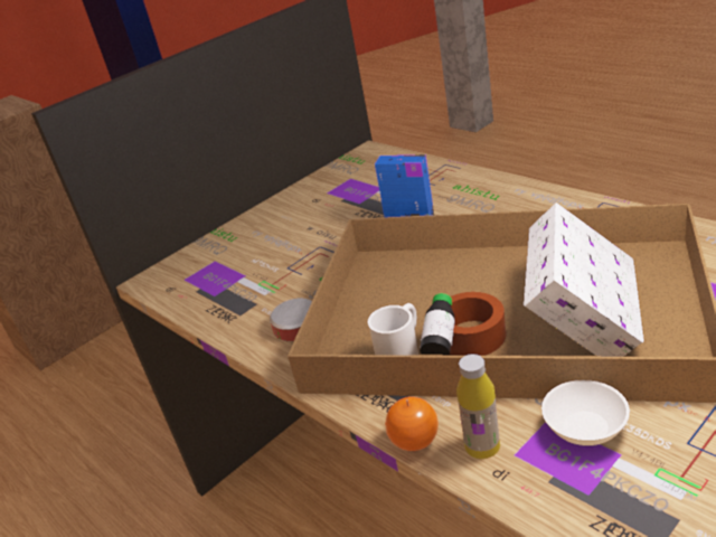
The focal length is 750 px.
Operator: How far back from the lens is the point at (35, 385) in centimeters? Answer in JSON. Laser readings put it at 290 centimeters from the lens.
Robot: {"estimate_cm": 290}
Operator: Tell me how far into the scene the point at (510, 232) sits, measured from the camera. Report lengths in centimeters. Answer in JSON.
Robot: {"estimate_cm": 166.8}
